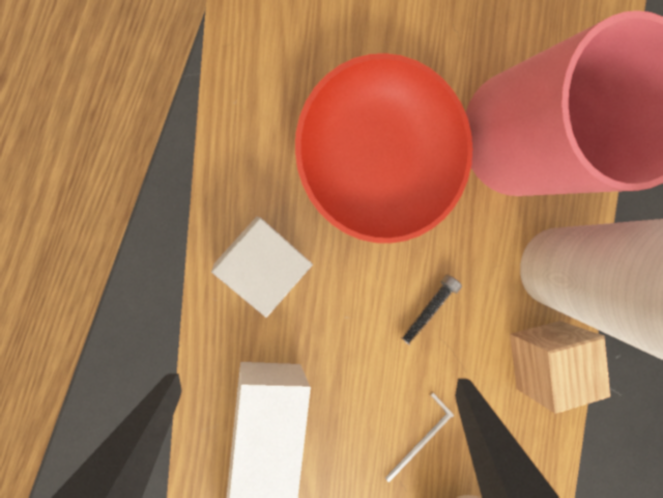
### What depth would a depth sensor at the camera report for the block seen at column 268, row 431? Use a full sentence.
The block seen at column 268, row 431 is at a depth of 227 millimeters.

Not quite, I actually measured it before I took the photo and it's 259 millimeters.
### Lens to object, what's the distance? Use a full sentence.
The block seen at column 268, row 431 has a depth from the camera of 259 millimeters.

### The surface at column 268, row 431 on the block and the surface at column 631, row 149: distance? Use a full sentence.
In the real scene, the surface at column 268, row 431 on the block and the surface at column 631, row 149 are separated by 278 millimeters, point to point.

